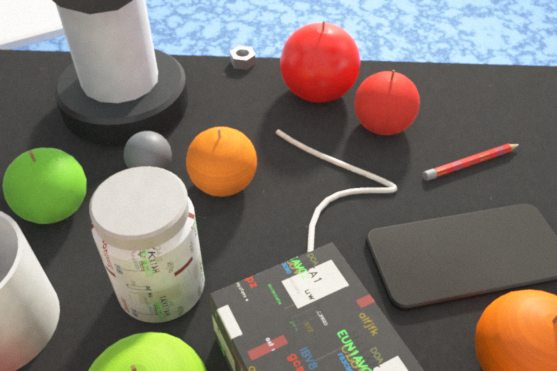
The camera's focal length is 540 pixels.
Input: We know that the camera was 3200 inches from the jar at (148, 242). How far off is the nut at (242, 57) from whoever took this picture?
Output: 24 inches.
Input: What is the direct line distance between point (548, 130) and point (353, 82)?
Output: 8.2 inches.
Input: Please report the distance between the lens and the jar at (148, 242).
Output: 3200 inches can't be right. It looks like about 13 inches.
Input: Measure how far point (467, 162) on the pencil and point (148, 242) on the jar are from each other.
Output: 12.7 inches.
